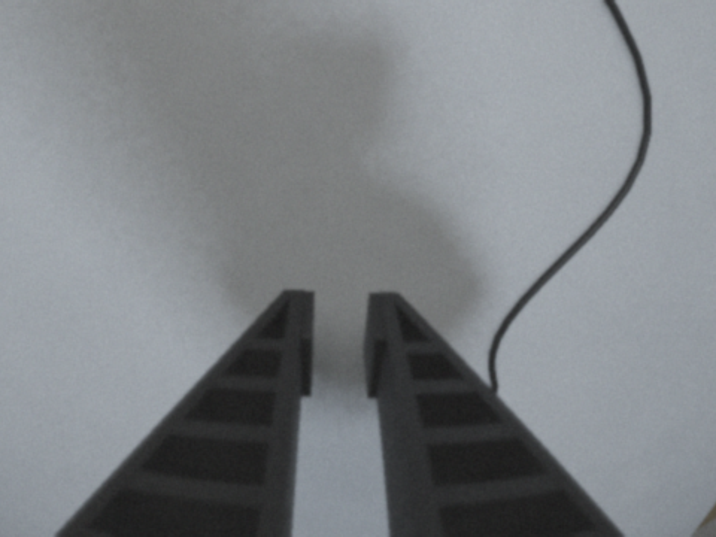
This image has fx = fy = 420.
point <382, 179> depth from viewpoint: 12.4 cm.
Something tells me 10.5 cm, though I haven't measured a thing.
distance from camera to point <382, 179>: 12.4 cm.
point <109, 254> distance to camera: 13.1 cm.
